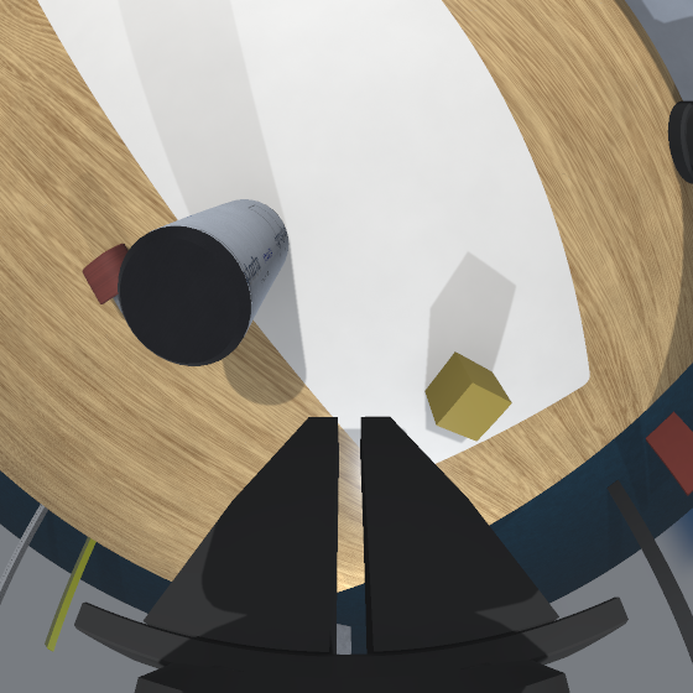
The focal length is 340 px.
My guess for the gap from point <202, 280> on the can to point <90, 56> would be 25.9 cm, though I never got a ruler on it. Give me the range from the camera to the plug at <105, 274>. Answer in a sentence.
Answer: Along the camera's viewing axis, the plug at <105, 274> is 21 cm out.
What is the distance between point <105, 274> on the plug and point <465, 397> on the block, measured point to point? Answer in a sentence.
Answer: Between point <105, 274> on the plug and point <465, 397> on the block, the distance is 29.3 cm.
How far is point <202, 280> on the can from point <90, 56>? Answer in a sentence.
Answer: Going straight from point <202, 280> on the can to point <90, 56> covers 25.6 cm.
